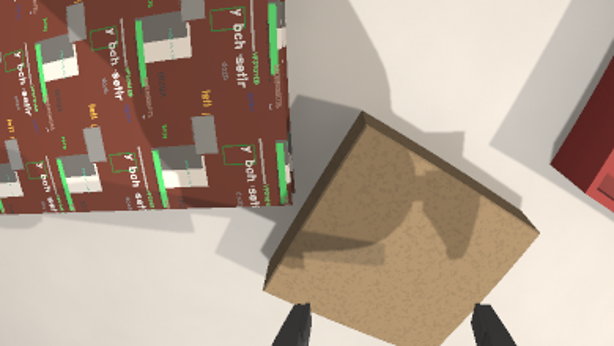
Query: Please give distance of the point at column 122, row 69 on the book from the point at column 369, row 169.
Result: 11.3 cm
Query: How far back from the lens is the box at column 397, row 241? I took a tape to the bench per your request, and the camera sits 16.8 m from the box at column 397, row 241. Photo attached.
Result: Roughly 16.8 cm. The 16.8 m figure must have the wrong number or unit.
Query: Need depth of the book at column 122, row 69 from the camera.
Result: 15.8 cm
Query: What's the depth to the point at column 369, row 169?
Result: 15.7 cm
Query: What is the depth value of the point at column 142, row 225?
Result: 20.3 cm
